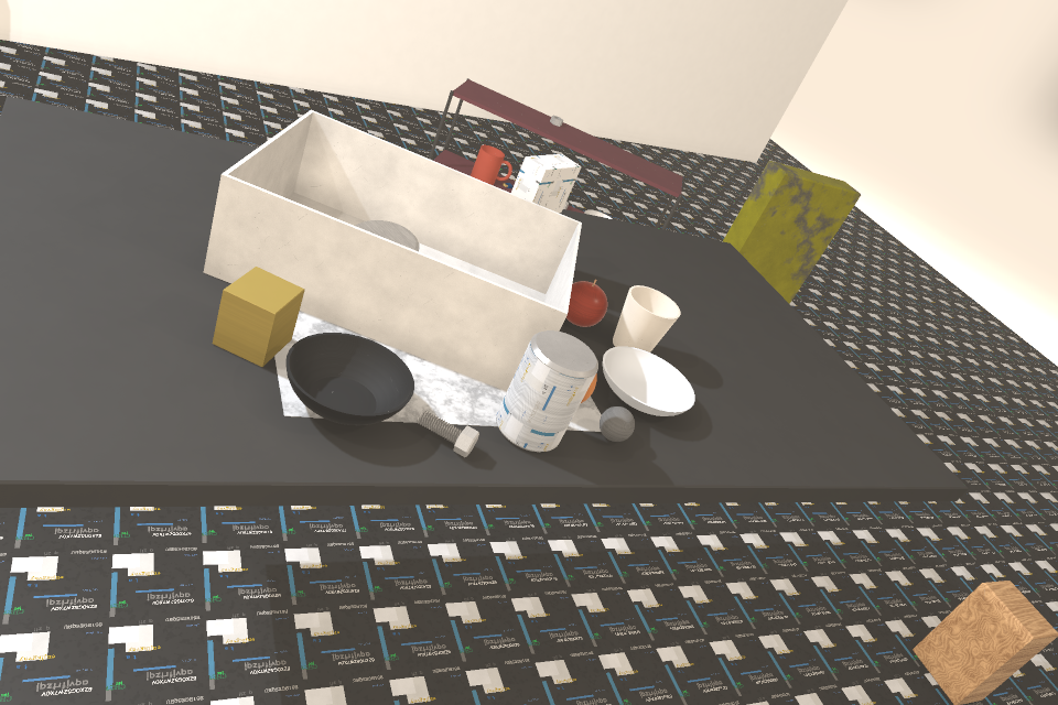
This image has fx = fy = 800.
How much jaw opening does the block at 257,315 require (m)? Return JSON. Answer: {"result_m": 0.075}
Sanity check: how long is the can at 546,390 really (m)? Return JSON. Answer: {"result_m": 0.126}
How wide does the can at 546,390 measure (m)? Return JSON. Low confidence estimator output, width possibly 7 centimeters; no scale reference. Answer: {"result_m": 0.071}
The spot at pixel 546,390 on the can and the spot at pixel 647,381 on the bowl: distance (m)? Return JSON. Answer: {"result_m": 0.279}
